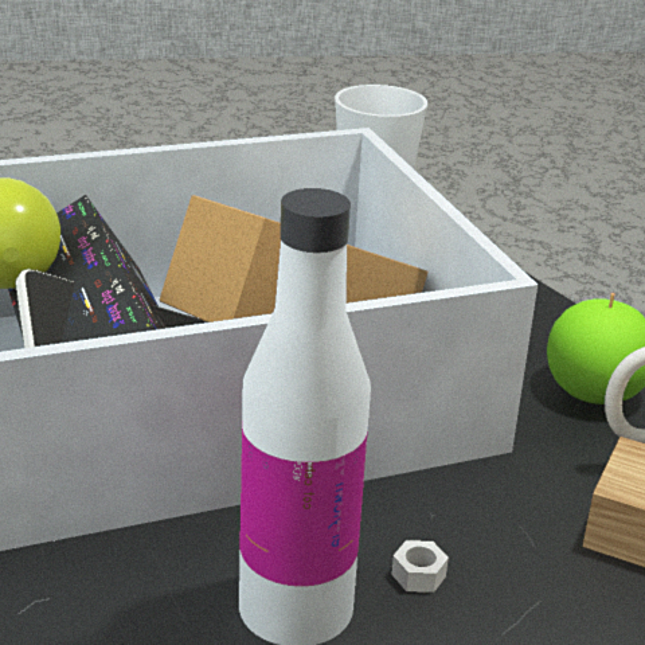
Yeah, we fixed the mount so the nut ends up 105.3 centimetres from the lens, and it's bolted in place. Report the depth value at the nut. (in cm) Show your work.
Distance ≈ 105.3 cm (from the question)
Answer: 105.3 cm
